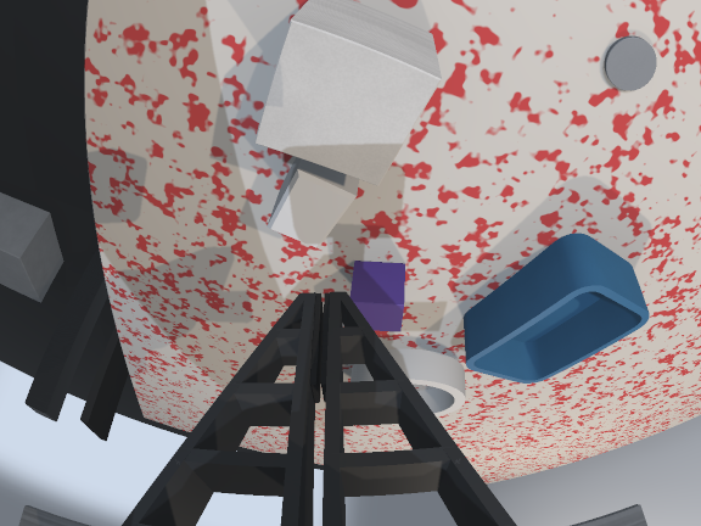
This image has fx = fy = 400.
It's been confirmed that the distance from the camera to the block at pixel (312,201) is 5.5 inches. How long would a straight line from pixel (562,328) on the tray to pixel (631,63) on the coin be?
6.8 inches
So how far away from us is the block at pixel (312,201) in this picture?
5.5 inches
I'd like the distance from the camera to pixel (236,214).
7.5 inches
